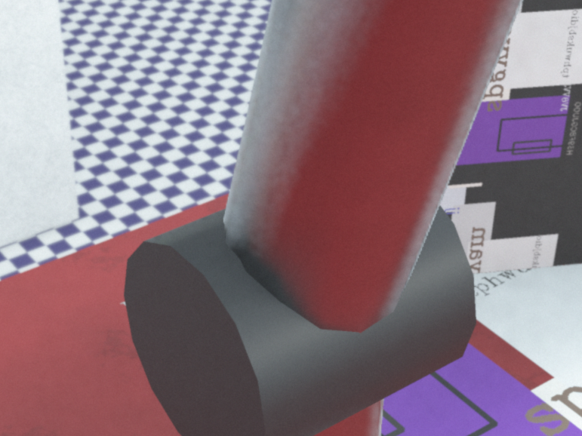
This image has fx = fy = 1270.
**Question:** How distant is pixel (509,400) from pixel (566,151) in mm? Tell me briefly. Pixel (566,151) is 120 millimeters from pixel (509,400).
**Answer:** A string stretched from pixel (566,151) to pixel (509,400) would measure 120 mm.

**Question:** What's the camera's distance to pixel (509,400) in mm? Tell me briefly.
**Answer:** Pixel (509,400) sits 538 mm from the camera.

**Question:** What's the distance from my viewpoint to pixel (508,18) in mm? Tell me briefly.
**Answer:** Seen from the camera, pixel (508,18) lies at a depth of 255 mm.

